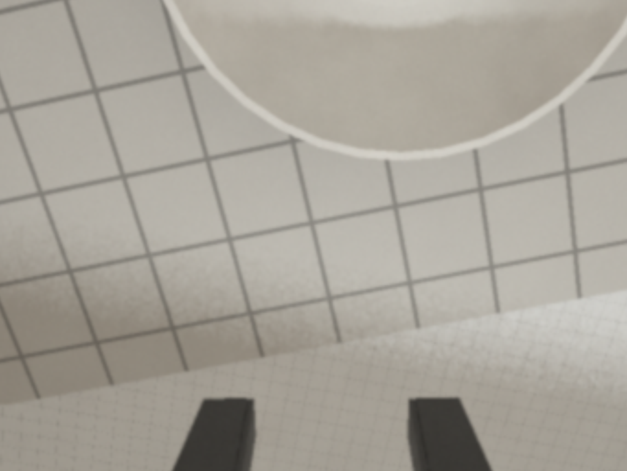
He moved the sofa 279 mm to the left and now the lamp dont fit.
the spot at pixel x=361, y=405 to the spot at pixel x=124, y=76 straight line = 189 mm.
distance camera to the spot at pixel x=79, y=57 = 303 mm.
